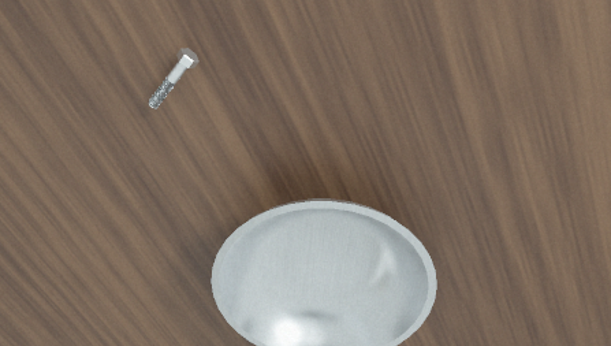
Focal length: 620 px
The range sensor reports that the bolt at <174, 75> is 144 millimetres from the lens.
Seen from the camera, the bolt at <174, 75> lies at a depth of 144 millimetres.
